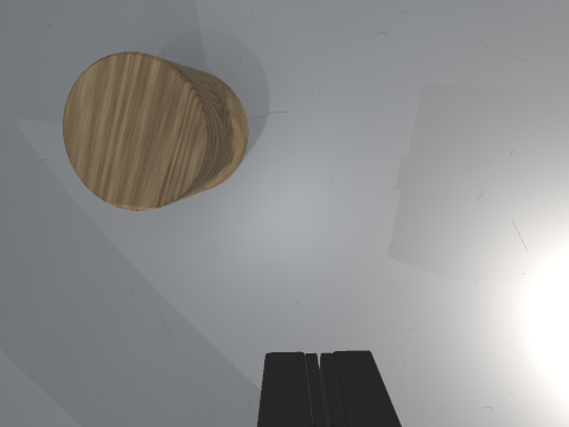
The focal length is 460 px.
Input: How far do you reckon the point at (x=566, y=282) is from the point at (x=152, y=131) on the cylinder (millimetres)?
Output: 197
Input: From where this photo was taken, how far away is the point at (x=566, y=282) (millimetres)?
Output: 217
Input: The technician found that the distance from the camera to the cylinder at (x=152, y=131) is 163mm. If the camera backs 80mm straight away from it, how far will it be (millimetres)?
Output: 243
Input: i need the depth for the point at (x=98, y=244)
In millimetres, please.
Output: 240
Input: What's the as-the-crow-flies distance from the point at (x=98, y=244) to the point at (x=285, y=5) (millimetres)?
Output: 150
